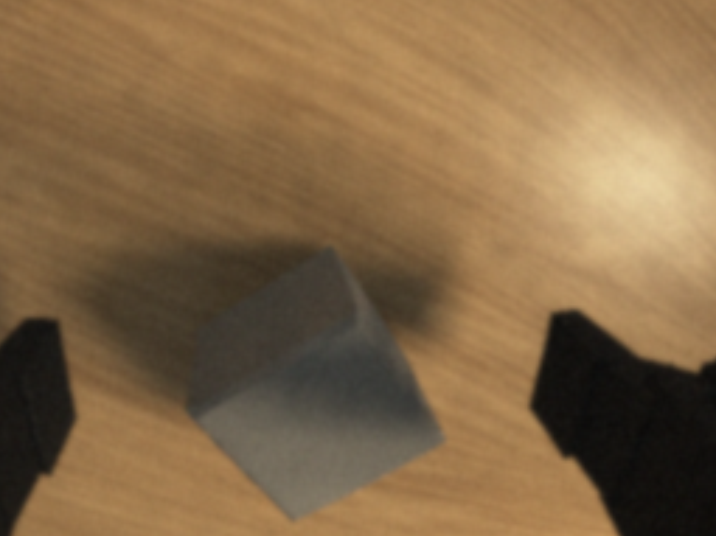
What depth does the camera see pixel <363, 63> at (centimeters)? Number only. 10.7
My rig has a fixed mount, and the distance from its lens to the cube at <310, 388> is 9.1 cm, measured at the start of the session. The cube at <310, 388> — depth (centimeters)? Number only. 9.1
